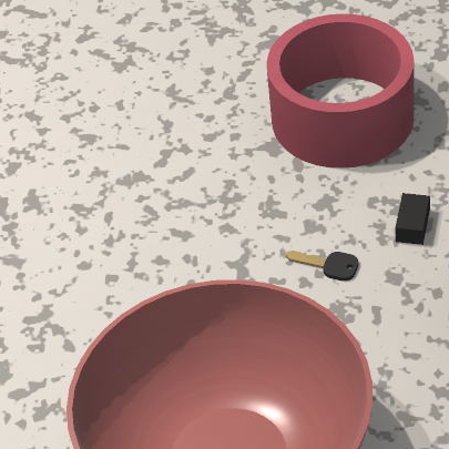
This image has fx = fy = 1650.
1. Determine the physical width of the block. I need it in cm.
1.8 cm.
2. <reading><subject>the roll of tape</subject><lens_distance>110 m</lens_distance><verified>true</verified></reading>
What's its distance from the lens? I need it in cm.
That 110 m doesn't fit this picture. I'd estimate 107.7 cm.
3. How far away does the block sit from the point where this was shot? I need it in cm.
98.4 cm.
